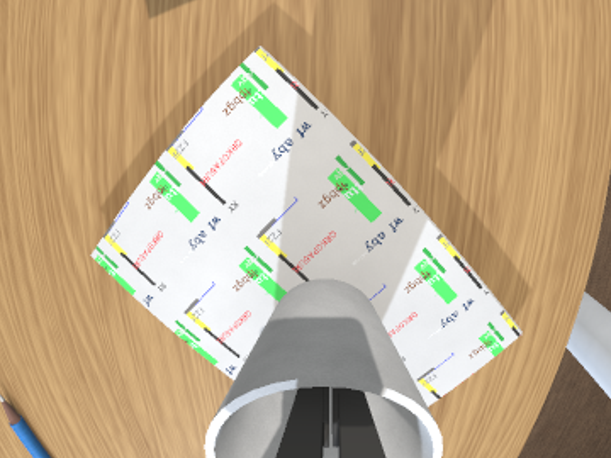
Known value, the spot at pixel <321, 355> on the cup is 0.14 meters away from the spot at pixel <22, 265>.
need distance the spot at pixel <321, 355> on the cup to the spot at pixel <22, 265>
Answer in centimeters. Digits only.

14

